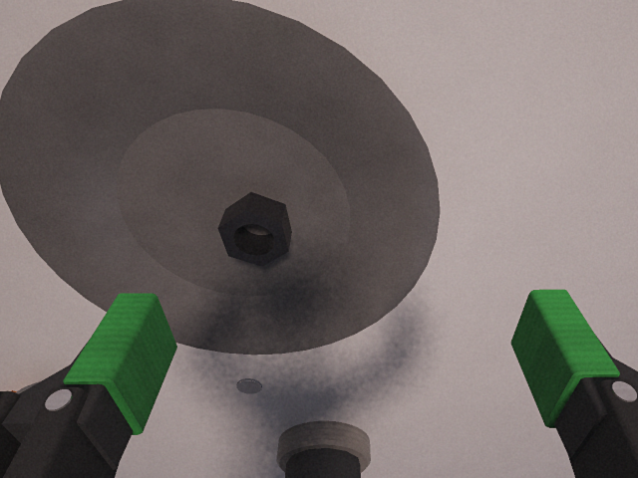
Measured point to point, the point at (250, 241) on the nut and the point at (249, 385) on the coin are 16.1 cm apart.
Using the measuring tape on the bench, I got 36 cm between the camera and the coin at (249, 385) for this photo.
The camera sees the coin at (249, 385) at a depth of 36 cm.
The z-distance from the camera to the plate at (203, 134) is 20.8 cm.
